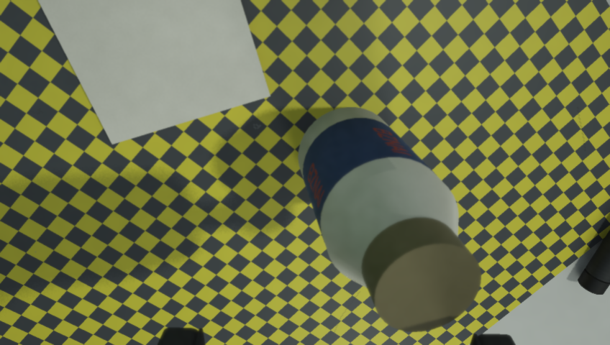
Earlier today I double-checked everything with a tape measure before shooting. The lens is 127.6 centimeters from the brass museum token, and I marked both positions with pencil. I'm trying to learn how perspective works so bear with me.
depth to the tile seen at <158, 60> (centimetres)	16.7
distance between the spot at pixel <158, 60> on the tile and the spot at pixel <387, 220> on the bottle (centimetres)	10.7
